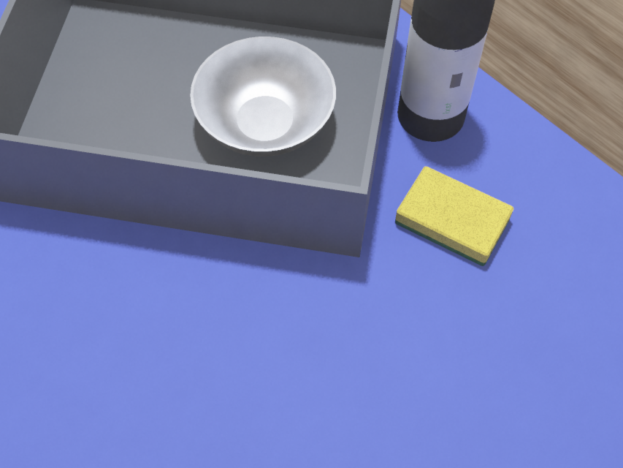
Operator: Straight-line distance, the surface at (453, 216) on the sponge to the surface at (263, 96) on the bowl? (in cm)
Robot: 26.1 centimeters.
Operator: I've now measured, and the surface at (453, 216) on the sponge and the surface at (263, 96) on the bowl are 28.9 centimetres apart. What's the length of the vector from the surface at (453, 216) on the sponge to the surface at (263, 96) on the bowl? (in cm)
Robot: 28.9 centimeters.
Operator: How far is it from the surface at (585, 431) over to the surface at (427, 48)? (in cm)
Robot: 43.2 centimeters.
